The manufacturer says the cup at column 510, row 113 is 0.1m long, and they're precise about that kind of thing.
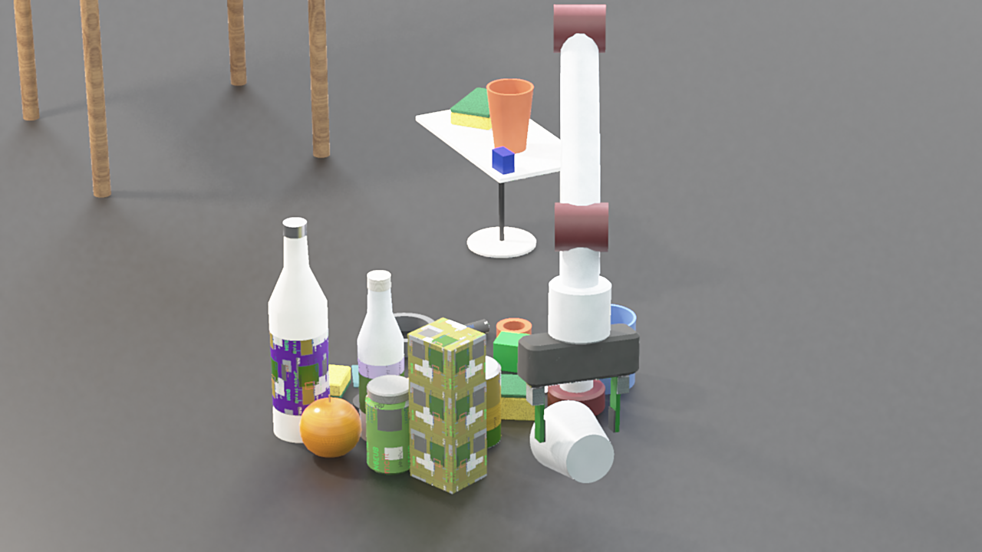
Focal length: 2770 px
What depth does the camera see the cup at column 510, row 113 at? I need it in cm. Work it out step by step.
True size: about 10.0 cm (as stated)
Edge pixels: (510, 79), (510, 149)
Size in pixels = 149 - 79 = 70 px
Distance = focal length * true size / size in pixels = 2770 * 10.0 / 70 = 395.7 cm
